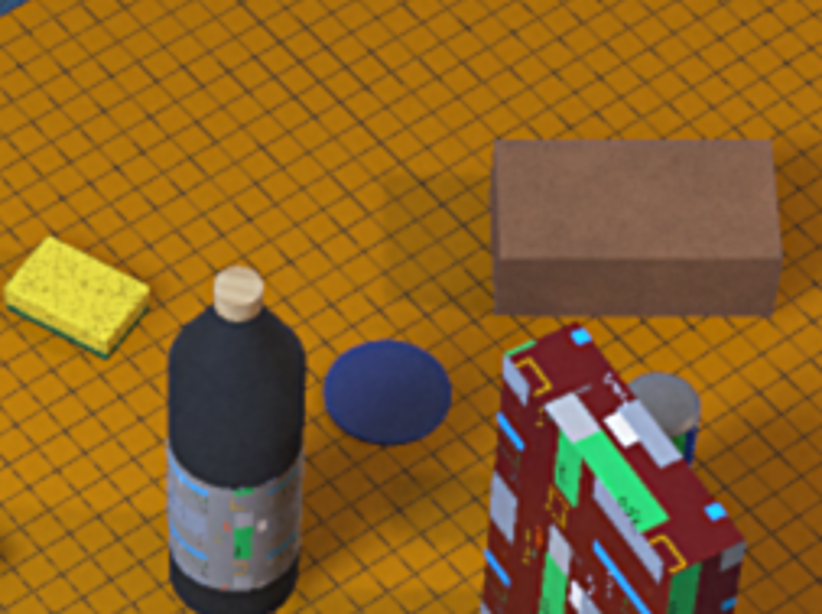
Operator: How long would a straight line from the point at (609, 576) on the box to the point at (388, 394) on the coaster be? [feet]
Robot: My estimate is 1.3 feet.
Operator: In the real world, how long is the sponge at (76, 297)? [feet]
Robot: Estimated 0.3 feet.
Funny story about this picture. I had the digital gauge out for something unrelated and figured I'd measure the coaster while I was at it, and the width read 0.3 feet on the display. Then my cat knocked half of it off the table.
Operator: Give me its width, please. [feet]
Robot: You said it's 0.3 feet.
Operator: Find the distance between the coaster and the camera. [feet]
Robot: 11.1 feet.
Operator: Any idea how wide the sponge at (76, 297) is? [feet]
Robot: 0.2 feet
